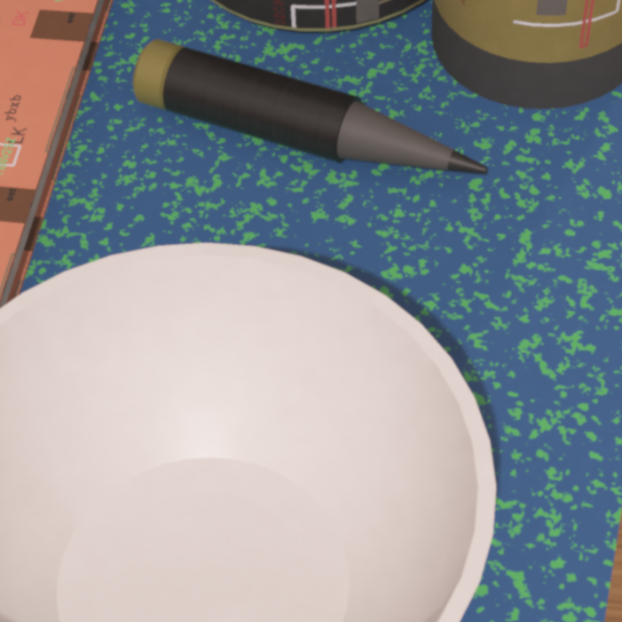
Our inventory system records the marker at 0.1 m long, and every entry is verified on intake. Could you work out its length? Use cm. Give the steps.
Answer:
True span ≈ 10.0 cm (from the question)
So the length is 10.0 cm.
